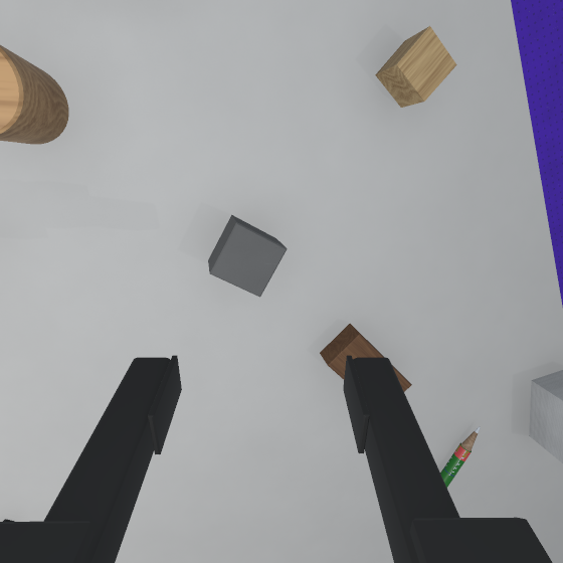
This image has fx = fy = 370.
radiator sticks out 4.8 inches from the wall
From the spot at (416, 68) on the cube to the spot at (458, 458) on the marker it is 13.8 inches.
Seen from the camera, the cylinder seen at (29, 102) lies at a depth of 6.7 inches.
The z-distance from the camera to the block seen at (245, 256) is 9.2 inches.
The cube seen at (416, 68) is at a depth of 9 inches.
